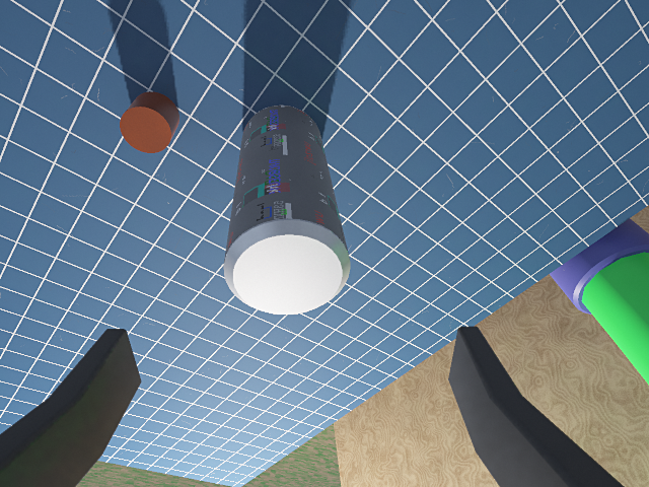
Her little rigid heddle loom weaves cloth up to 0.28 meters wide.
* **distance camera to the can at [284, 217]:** 0.15 meters
